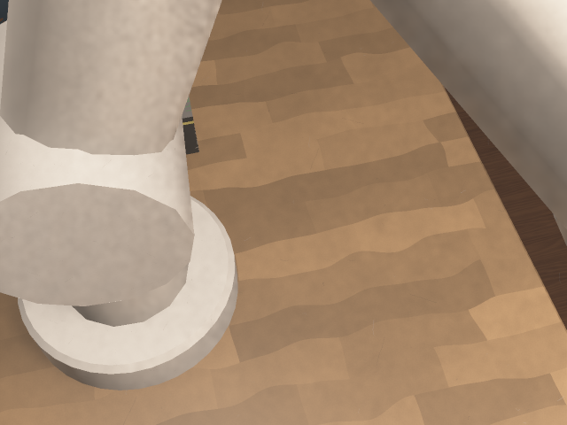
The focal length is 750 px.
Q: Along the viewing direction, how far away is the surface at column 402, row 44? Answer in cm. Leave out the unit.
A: 64.6
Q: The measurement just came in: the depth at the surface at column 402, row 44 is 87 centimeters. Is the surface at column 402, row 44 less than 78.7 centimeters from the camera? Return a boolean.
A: false
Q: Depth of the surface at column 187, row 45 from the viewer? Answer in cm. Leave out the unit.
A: 40.1
